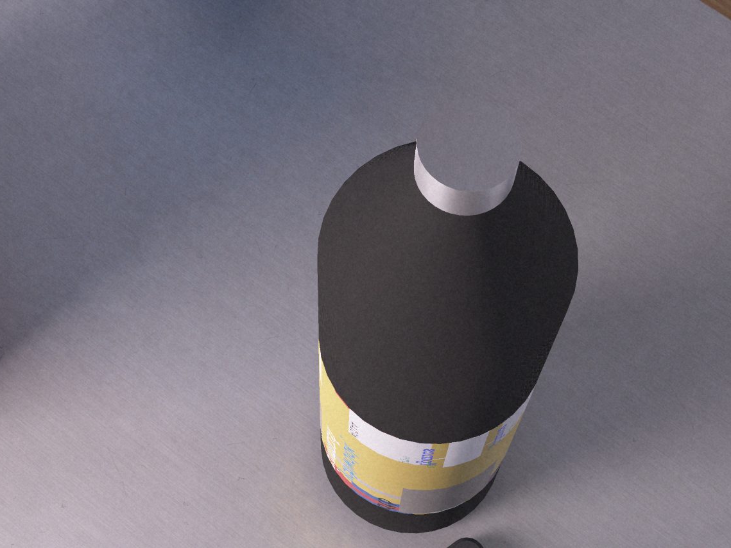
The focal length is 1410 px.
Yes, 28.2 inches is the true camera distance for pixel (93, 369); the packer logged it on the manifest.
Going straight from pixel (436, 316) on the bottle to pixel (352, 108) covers 13.5 inches.
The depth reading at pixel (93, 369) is 28.2 inches.
